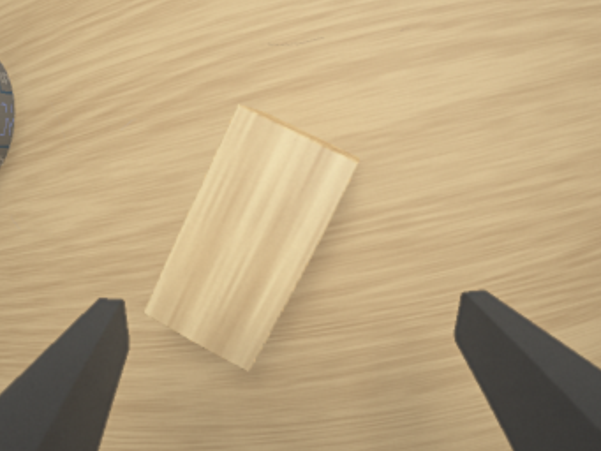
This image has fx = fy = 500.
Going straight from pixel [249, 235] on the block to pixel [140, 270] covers 8 cm.
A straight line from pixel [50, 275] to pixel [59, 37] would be 11 cm long.
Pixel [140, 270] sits 21 cm from the camera.
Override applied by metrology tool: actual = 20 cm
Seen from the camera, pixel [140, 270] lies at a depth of 20 cm.
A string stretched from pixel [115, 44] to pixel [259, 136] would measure 9 cm.
